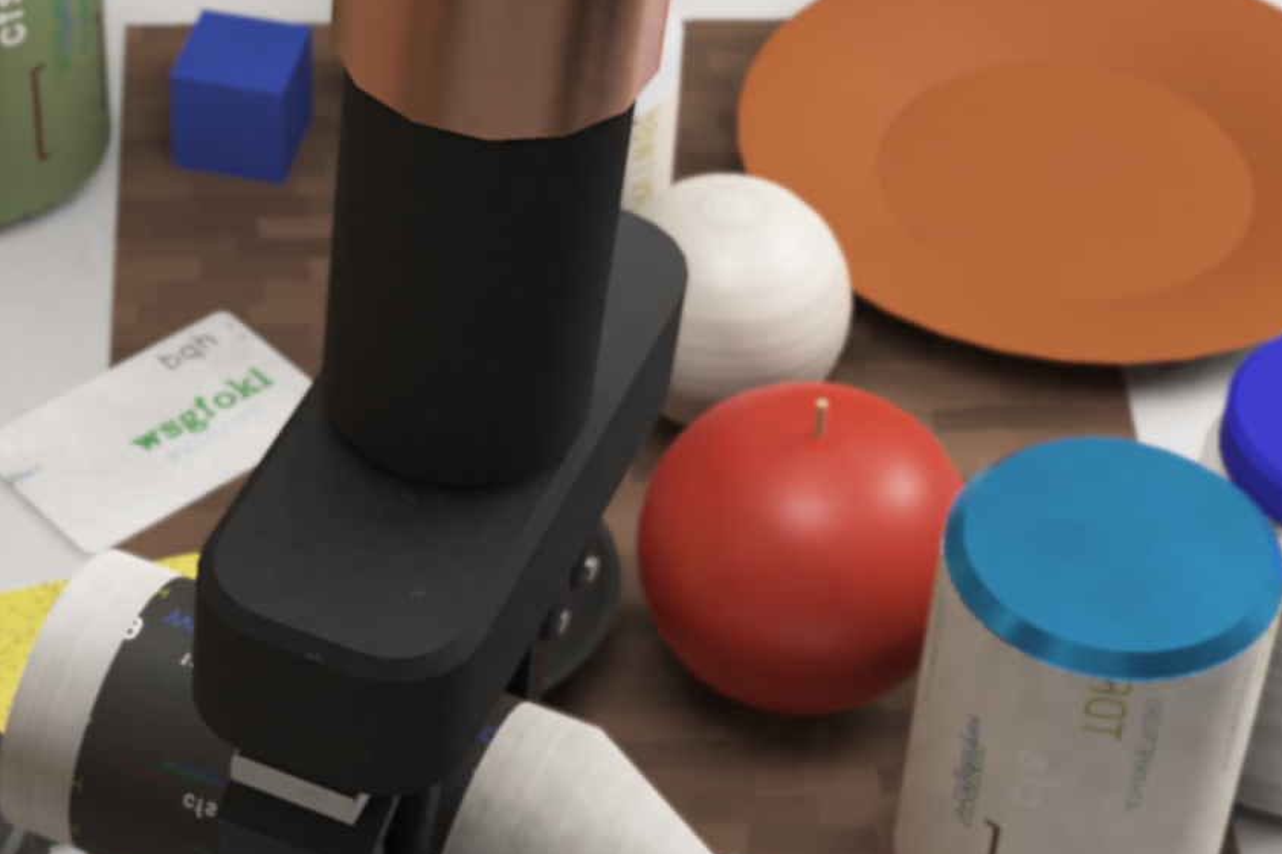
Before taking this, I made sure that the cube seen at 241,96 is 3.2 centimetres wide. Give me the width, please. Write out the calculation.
Real span: about 3.2 cm (given)
So the width is 3.2 cm.
